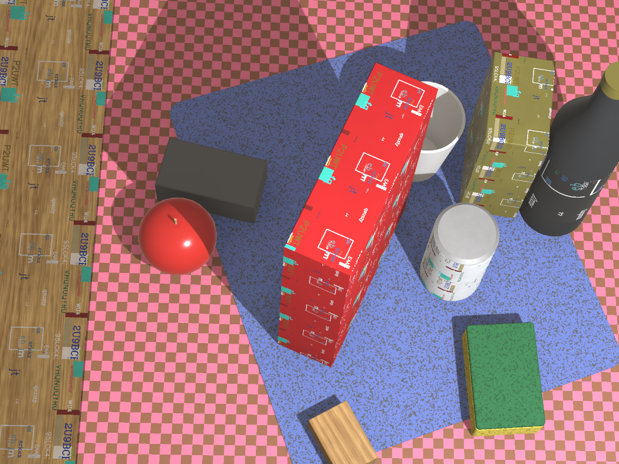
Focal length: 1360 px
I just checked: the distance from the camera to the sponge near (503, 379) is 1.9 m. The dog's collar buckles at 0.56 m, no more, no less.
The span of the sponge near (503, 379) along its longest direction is 0.16 m.
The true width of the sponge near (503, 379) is 0.1 m.
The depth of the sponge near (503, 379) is 1.9 m.
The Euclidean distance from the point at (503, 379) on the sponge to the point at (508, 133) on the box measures 0.35 m.
